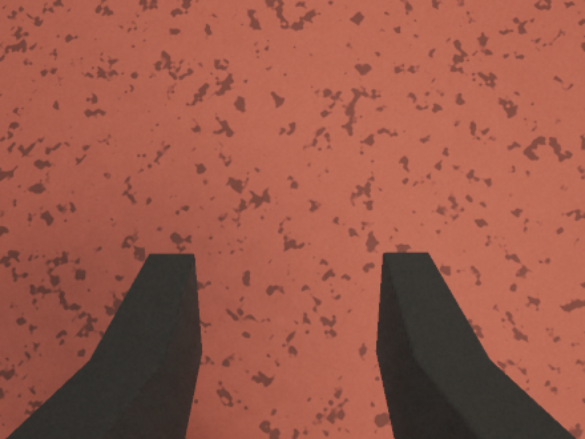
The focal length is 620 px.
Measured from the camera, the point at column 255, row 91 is 20.4 cm away.
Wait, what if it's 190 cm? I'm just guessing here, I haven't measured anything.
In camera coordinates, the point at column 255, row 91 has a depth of 20.4 cm.
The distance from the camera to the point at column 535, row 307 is 18.5 cm.
